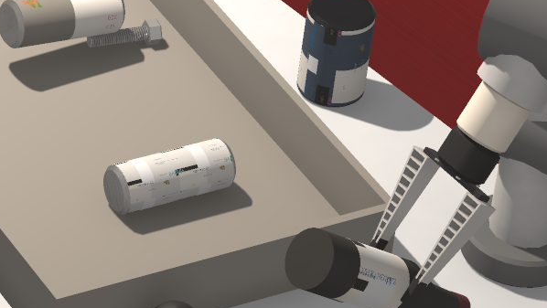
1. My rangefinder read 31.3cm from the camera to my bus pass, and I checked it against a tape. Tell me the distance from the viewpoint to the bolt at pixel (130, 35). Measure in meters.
4.94 m
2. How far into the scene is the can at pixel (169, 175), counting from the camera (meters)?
4.7 m
